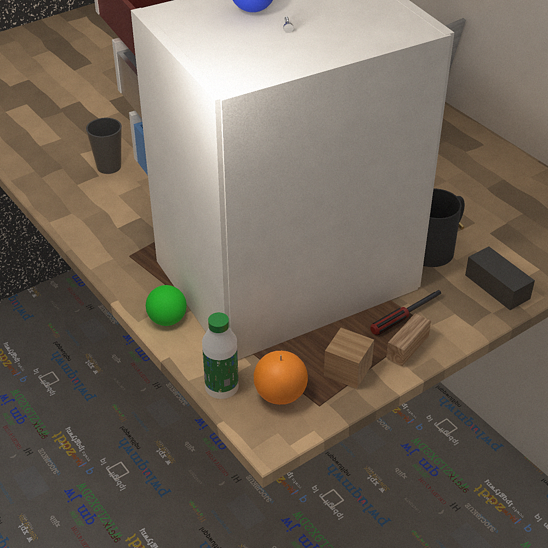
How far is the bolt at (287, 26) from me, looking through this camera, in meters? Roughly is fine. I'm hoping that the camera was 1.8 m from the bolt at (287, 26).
~1.4 m

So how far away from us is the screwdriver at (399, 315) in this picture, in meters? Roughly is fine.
~1.6 m

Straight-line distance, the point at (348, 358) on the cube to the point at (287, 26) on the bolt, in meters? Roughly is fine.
~0.5 m

